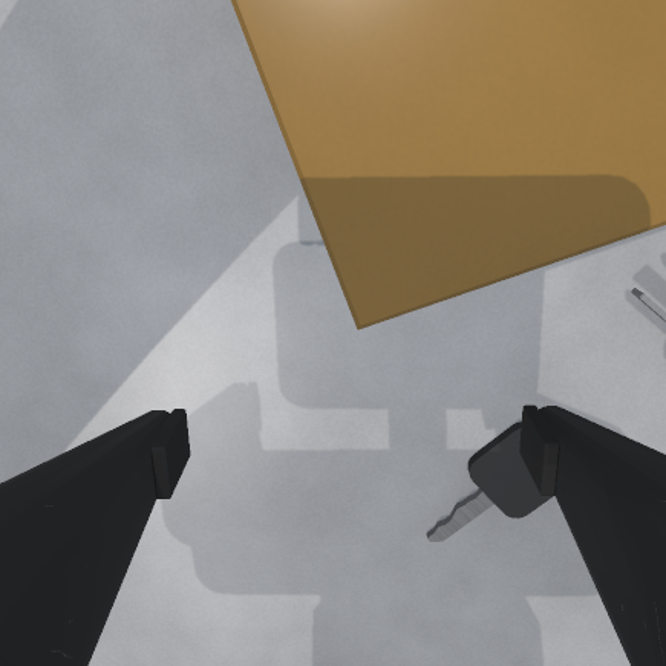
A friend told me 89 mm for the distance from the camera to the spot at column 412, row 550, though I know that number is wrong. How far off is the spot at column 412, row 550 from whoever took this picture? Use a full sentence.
The distance from the camera to the spot at column 412, row 550 is 199 mm.

